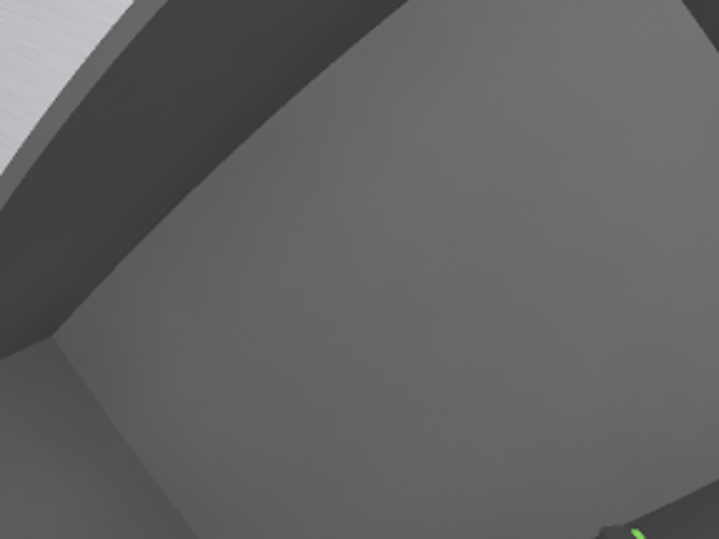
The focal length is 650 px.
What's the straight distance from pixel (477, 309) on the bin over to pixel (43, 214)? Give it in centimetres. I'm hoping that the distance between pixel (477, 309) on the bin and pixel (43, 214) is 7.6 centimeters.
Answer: Around 9.8 centimeters.
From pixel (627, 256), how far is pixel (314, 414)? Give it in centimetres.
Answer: Somewhere around 9.2 centimeters.
